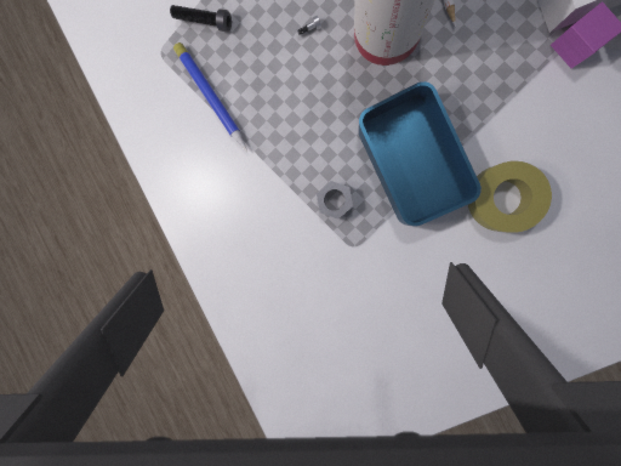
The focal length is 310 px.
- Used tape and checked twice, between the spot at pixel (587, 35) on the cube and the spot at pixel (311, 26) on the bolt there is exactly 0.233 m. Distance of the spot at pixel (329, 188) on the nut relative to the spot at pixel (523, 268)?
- I get 0.199 m.
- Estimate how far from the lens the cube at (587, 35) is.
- 0.255 m from the camera.
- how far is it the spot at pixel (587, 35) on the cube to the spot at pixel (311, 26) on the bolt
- From what you told me, 0.233 m.
